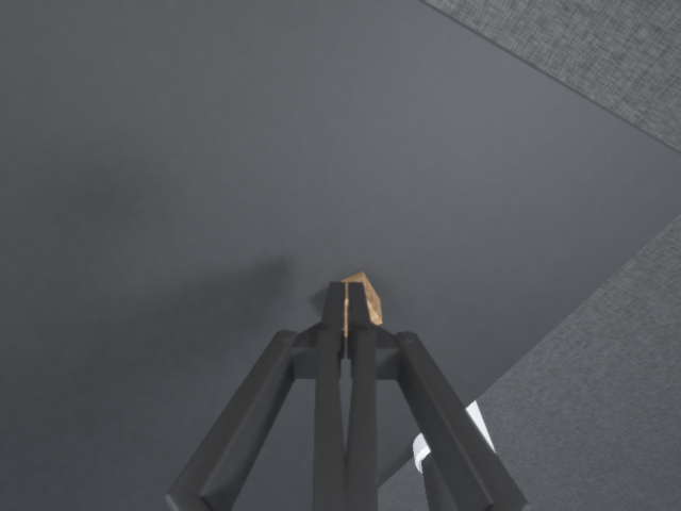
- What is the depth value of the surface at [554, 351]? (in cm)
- 110.2 cm
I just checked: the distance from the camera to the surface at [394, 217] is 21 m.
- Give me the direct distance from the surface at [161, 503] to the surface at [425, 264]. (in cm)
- 57.8 cm
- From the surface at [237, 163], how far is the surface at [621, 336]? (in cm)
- 143.6 cm
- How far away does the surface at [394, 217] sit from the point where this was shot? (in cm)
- It looks closer to 21 cm, so I'd double-check that 21 m.
